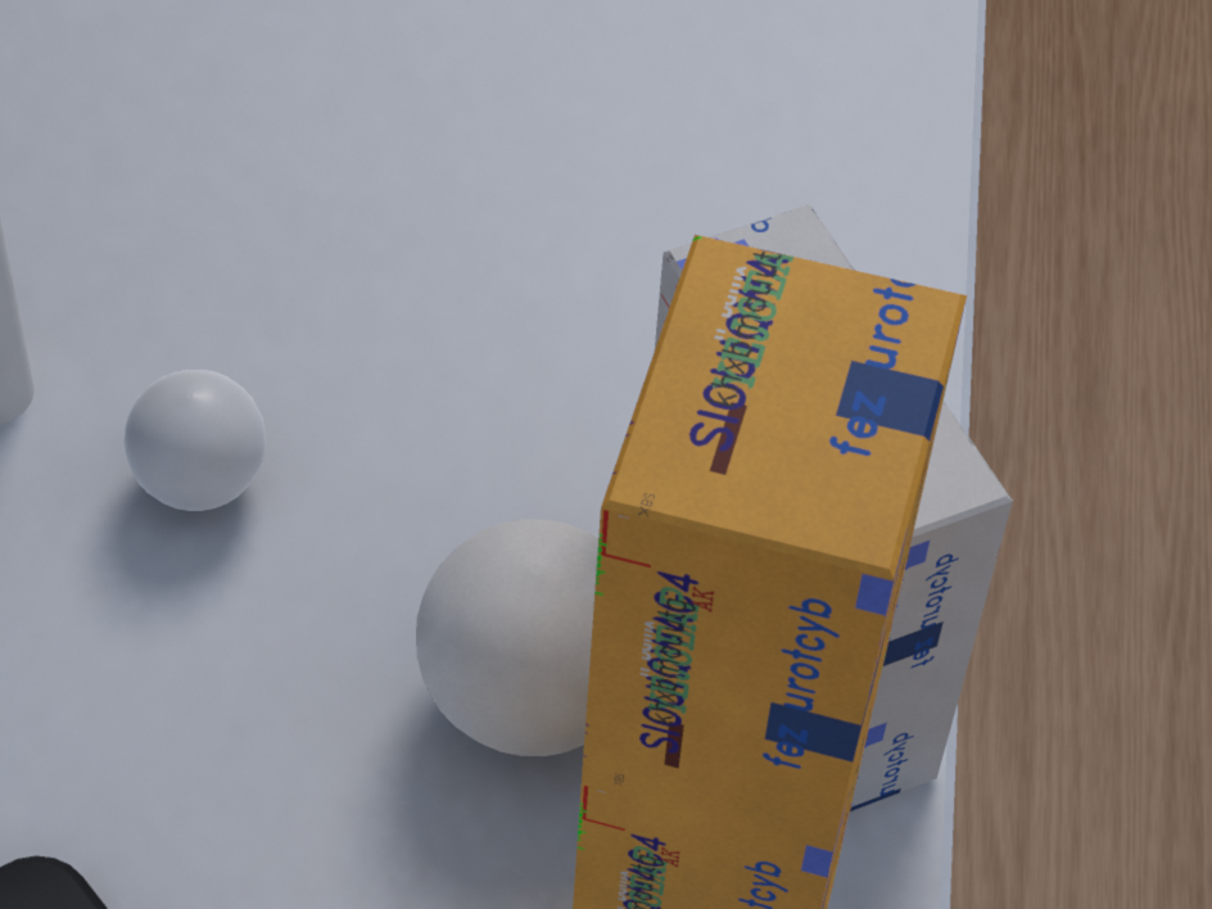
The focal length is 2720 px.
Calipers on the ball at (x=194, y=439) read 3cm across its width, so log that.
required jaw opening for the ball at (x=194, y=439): 3cm
